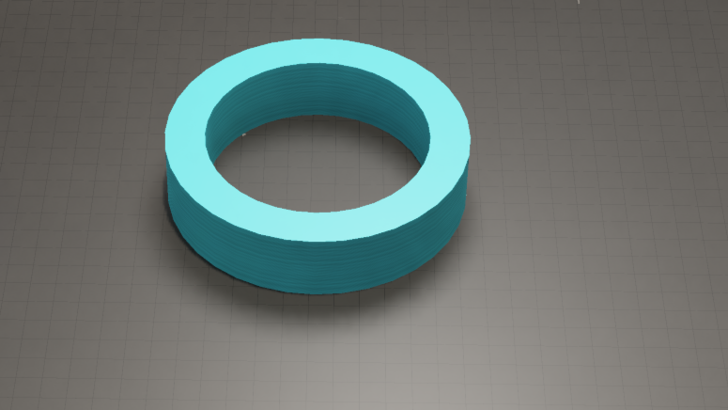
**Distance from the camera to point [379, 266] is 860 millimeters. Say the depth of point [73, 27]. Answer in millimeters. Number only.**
984

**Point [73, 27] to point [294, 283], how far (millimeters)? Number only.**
199

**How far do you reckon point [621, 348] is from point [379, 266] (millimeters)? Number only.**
102

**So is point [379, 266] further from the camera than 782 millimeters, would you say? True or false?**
true

